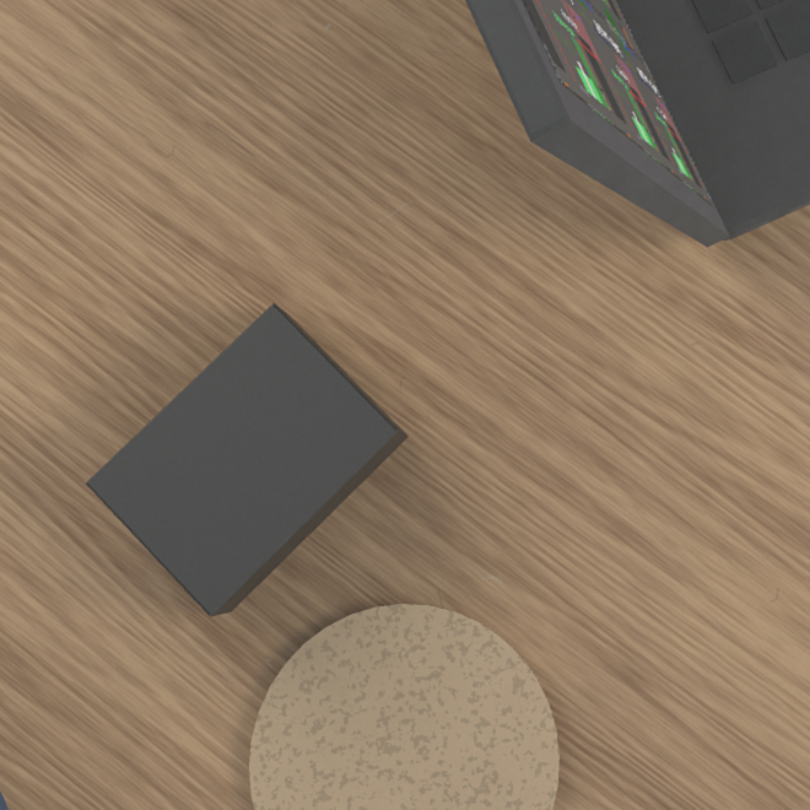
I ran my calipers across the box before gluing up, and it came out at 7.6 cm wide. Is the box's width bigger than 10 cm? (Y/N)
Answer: N.
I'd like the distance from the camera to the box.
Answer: The camera is 42.1 cm from the box.
